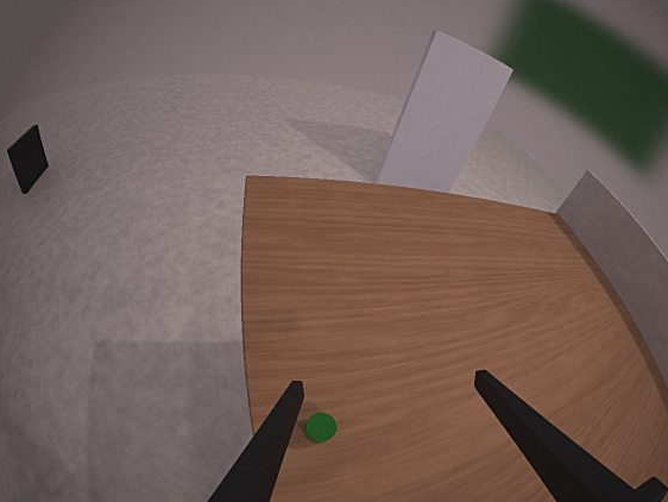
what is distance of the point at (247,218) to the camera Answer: approx. 35.5cm
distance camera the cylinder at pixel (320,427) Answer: approx. 18.6cm
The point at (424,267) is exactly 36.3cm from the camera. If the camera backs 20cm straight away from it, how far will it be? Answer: 56.3cm
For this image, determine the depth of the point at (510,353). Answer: approx. 28.9cm
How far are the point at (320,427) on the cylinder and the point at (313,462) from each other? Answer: approx. 3.5cm
